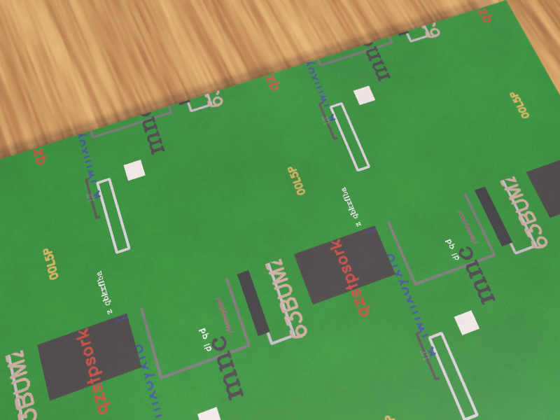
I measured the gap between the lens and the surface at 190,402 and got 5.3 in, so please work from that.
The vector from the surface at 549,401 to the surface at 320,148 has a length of 3.5 in.
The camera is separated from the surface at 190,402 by 5.3 in.
